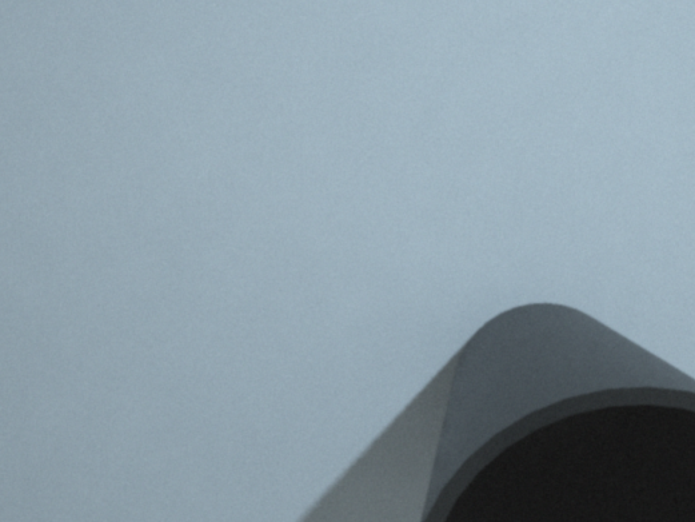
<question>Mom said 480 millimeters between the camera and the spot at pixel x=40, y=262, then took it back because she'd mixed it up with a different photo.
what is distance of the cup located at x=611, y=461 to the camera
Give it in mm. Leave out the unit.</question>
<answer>200</answer>
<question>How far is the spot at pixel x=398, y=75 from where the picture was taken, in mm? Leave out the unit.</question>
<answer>199</answer>
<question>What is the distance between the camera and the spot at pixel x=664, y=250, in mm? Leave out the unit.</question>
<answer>201</answer>
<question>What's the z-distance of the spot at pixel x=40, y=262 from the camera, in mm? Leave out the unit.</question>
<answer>221</answer>
